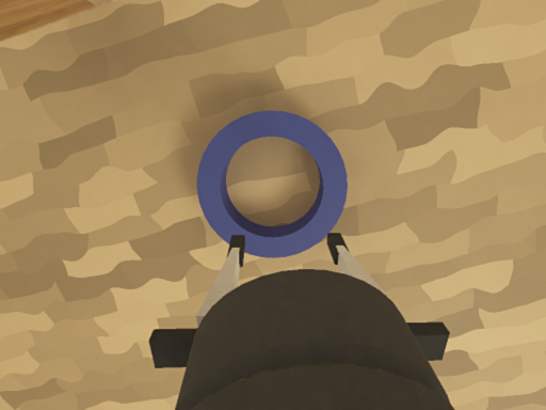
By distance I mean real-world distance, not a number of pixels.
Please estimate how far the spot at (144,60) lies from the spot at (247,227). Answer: ~14.6 cm
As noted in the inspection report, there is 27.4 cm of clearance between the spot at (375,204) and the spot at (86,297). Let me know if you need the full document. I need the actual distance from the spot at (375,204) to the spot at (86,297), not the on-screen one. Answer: 27.4 cm
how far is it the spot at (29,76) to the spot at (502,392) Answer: ~50.1 cm
